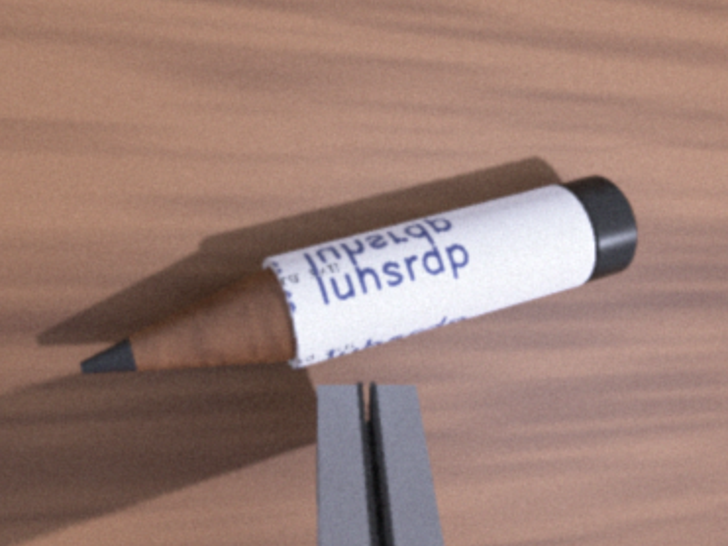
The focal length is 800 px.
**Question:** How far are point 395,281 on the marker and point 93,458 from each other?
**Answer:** 5.9 cm

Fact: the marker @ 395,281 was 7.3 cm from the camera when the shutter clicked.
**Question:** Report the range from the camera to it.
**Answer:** 7.3 cm

